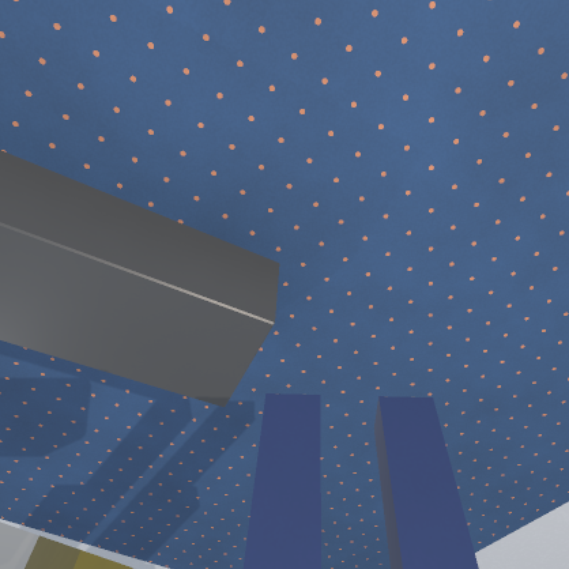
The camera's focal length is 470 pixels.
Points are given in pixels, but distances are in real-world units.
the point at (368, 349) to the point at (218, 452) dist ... 9.6 centimeters
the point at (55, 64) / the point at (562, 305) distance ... 19 centimeters
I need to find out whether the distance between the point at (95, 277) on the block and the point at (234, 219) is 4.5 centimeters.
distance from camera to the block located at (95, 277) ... 13.2 centimeters
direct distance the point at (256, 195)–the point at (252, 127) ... 2.2 centimeters
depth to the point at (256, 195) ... 15.2 centimeters
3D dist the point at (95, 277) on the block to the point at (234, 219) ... 4.8 centimeters
